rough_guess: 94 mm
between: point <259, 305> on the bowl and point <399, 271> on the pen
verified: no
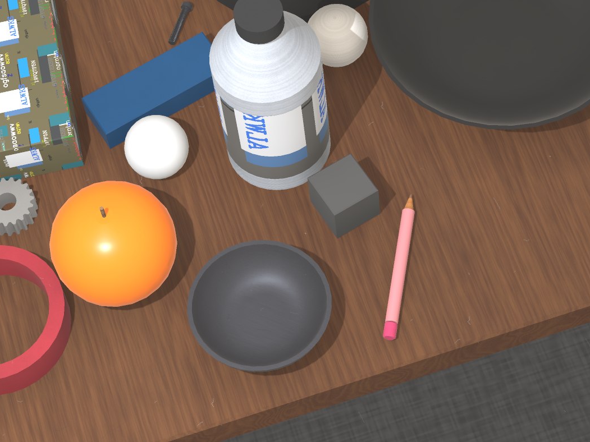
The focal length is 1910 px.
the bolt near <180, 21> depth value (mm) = 1334
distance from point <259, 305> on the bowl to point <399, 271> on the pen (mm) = 93
